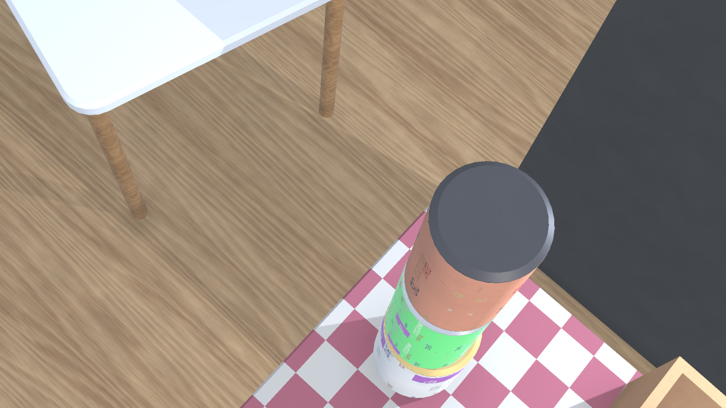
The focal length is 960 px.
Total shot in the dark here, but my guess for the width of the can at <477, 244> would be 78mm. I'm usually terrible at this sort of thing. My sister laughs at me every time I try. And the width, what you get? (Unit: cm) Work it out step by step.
Distance ≈ 49.3 cm
Edge pixels: (428, 207), (521, 285)
Size in pixels = sqrt((521 - 428)^2 + (285 - 207)^2) = 121 px
Actual size = distance * size in pixels / focal length = 49.3 * 121 / 960 = 6.2 cm
